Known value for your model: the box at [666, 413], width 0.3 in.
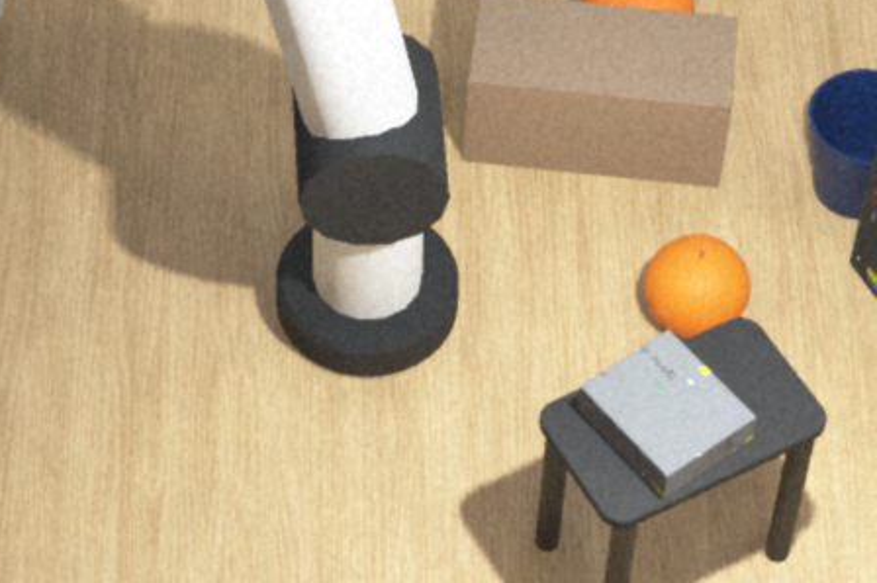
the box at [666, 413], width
That 0.3 in doesn't fit this picture. I'd estimate 0.3 ft.
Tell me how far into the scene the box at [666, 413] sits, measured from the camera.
~5.9 ft
